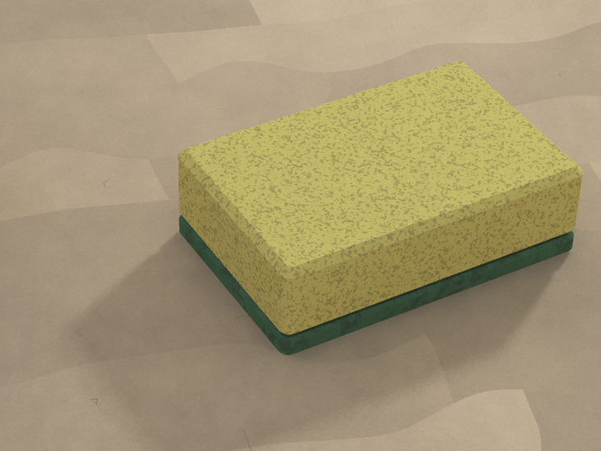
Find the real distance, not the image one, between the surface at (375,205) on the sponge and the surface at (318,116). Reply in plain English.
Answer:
Around 41 millimeters, point to point.
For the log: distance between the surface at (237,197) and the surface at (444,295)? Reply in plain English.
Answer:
They're about 61 millimeters apart.
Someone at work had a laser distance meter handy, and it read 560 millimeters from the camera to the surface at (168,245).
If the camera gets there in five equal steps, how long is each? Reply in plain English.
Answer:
Going by the figure you gave, it's 112 millimeters.
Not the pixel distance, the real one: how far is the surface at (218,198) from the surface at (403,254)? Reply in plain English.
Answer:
Straight line: 50 millimeters.
